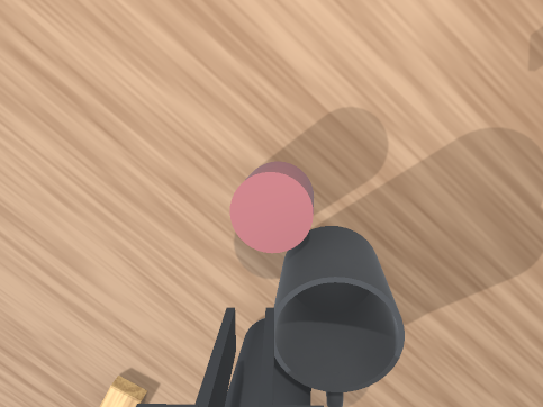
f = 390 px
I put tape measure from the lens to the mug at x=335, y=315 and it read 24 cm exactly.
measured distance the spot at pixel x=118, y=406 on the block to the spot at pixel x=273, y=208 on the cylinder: 19.9 cm
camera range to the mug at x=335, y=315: 24 cm
